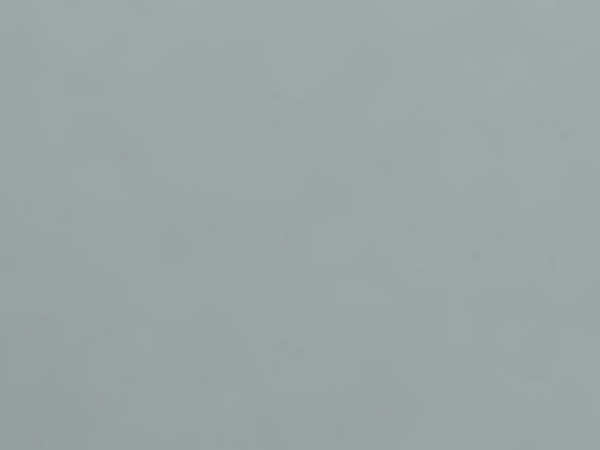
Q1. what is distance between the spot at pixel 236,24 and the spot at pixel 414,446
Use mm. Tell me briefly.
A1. About 118 millimeters, straight-line.

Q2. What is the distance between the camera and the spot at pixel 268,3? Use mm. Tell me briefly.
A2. The depth is 875 millimeters.

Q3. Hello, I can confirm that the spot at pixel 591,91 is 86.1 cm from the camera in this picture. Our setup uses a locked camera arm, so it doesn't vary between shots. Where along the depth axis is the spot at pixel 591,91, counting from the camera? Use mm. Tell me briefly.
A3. That's given as 861 millimeters.

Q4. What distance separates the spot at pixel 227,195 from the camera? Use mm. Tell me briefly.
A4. Depth: 900 millimeters.

